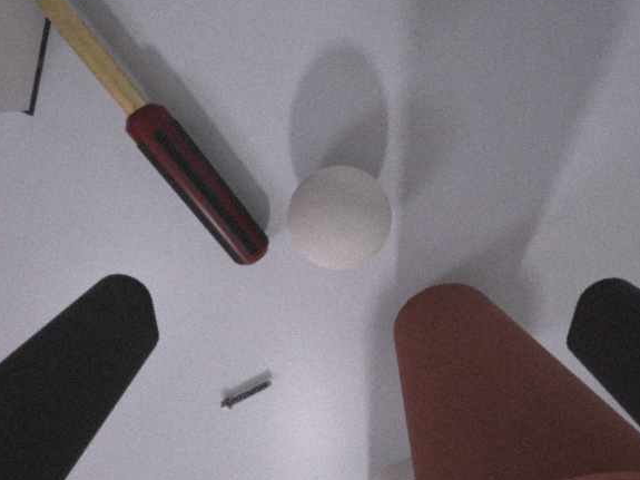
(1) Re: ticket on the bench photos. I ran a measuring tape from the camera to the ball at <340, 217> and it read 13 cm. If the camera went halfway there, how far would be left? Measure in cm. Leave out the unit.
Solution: 6.5
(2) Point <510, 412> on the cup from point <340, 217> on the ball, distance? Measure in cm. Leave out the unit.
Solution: 8.1
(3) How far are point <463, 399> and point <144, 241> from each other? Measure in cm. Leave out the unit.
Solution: 15.4
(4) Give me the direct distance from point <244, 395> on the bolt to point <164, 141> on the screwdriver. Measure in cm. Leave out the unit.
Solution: 14.9
